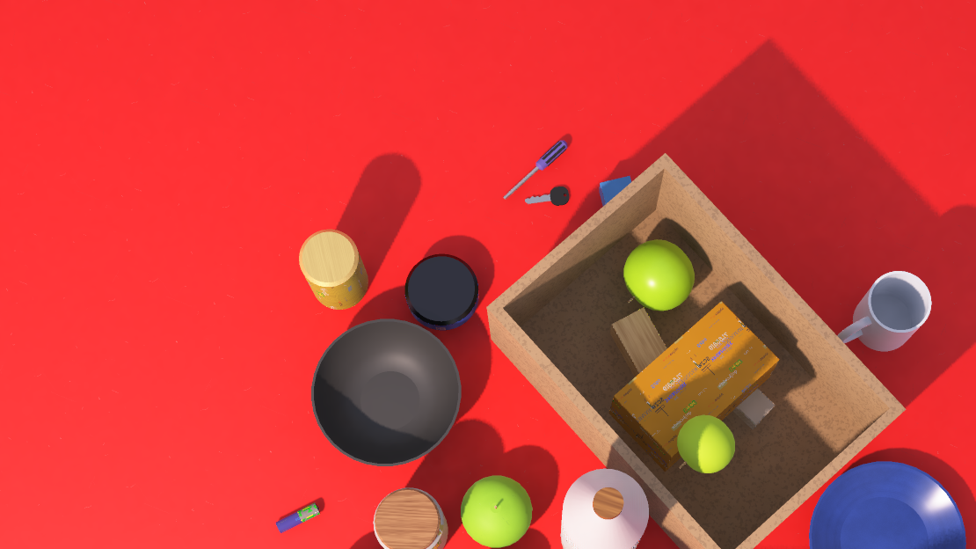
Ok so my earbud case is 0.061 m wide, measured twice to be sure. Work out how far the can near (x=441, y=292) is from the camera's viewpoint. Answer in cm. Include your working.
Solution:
True span ~ 8.4 cm
Endpoints: (407, 303), (476, 280)
Span in the image = sqrt((476 - 407)**2 + (303 - 280)**2) = 73 px
Focal length ~ 1830 px
Depth = focal length * true span / span in the image = 1830 * 8.4 / 73 = 210.6 cm
